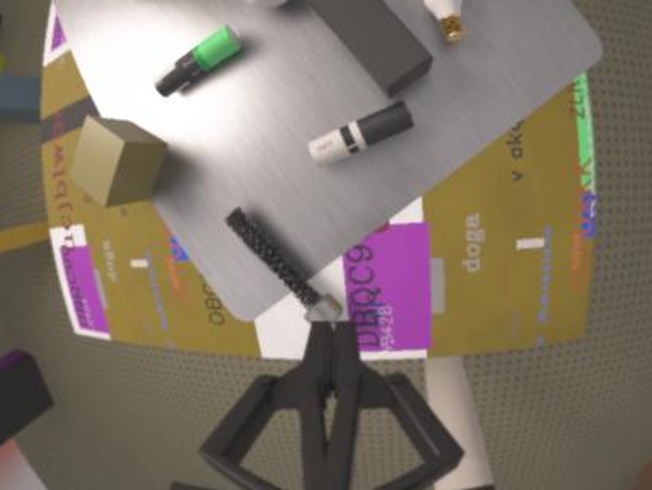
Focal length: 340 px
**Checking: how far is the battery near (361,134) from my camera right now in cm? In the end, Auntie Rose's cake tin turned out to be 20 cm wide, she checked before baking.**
Roughly 19.6 cm from the viewpoint.

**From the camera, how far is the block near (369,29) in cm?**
The camera is 16.9 cm from the block near (369,29).

